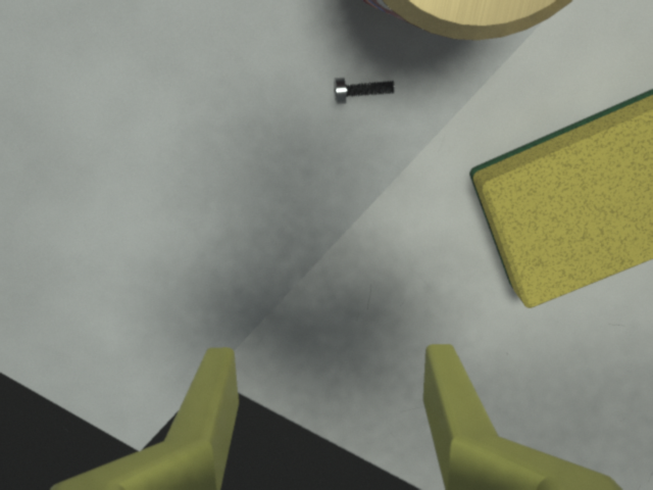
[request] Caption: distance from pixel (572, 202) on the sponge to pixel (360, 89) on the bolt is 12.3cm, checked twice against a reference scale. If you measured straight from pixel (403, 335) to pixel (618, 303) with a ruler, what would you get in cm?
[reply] It comes to 13.3 cm.
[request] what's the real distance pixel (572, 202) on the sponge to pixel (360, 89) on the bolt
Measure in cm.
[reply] 12.3 cm
